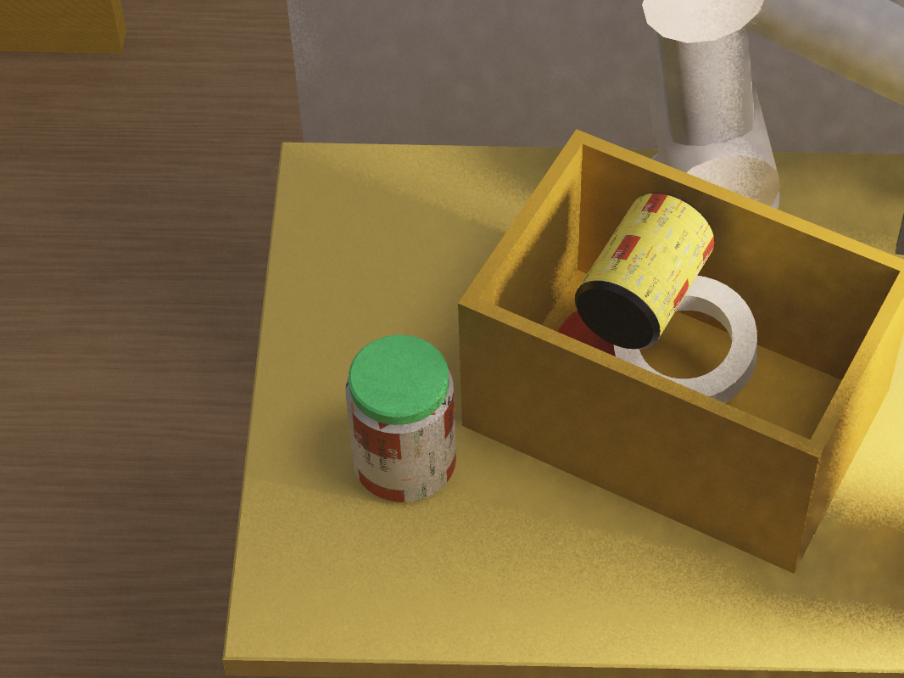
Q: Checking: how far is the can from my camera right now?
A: 1.66 metres.
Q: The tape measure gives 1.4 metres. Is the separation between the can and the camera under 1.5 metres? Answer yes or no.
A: yes
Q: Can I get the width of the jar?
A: 0.07 metres
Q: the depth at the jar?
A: It's 1.39 metres away.
